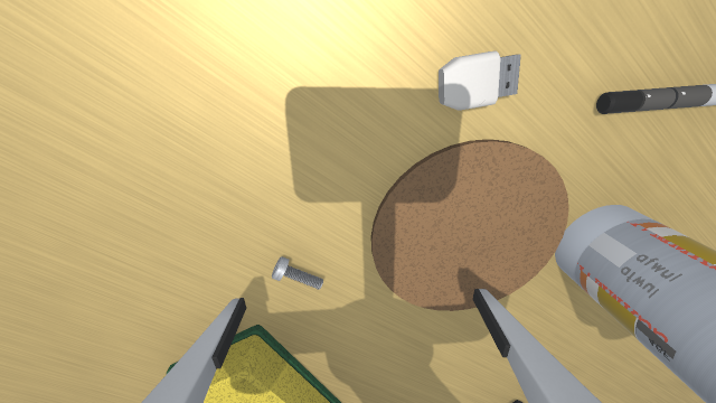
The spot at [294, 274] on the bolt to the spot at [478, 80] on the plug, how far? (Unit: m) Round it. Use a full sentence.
The vector from the spot at [294, 274] on the bolt to the spot at [478, 80] on the plug has a length of 0.12 m.
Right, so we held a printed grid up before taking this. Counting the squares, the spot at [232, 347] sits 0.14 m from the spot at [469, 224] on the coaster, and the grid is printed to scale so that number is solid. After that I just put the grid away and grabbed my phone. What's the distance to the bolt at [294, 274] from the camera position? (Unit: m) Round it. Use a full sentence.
Measured from the camera, the bolt at [294, 274] is 0.14 m away.
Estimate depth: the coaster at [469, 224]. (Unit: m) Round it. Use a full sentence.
Seen from the camera, the coaster at [469, 224] lies at a depth of 0.14 m.
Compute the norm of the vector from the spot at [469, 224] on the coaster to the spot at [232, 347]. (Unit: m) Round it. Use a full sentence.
The vector from the spot at [469, 224] on the coaster to the spot at [232, 347] has a length of 0.14 m.
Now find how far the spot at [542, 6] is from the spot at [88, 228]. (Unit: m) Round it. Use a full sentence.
The straight-line distance between the spot at [88, 228] and the spot at [542, 6] is 0.21 m.
